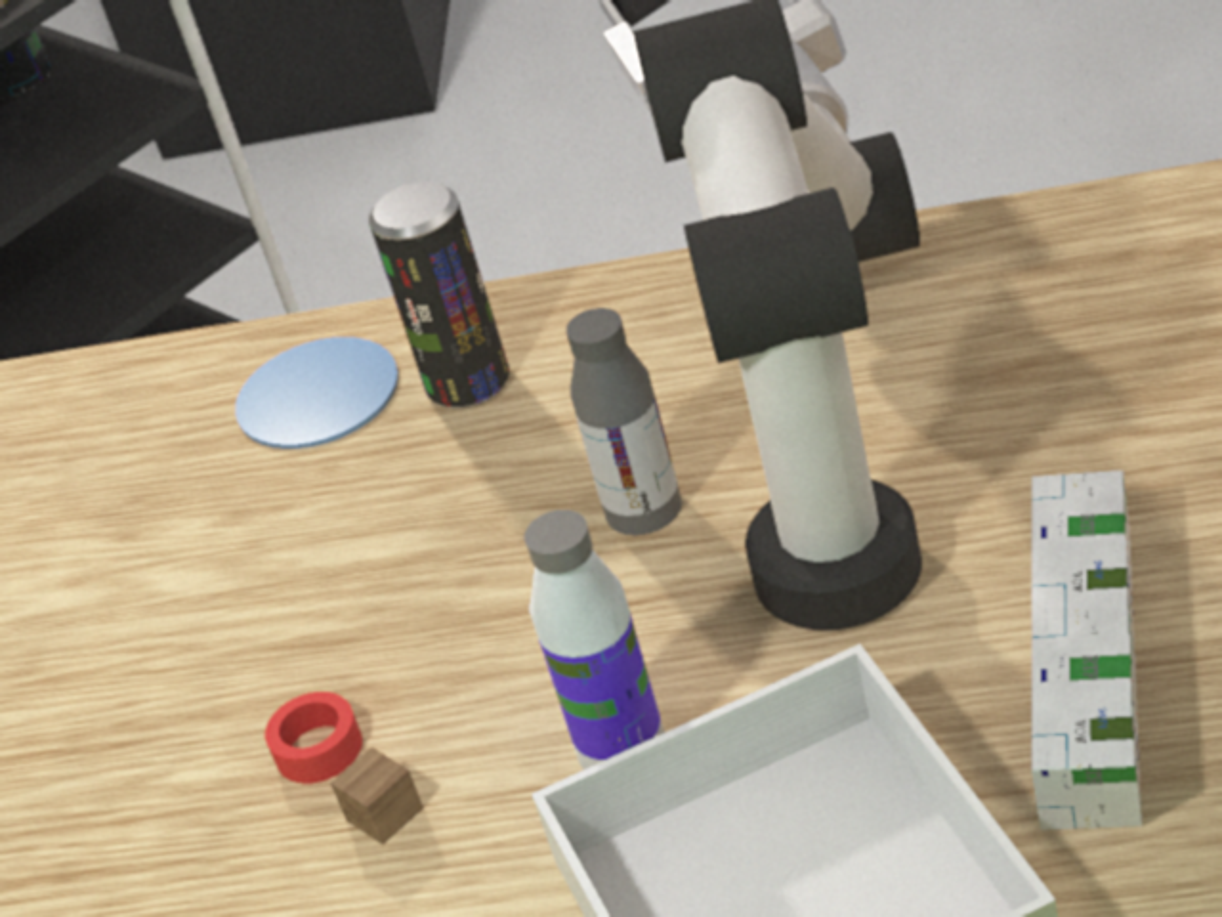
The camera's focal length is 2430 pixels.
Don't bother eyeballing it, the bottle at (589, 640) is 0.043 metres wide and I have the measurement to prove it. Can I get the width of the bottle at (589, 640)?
0.043 metres
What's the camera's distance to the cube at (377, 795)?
1.178 metres
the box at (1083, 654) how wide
0.046 metres
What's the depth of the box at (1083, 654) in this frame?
1.131 metres
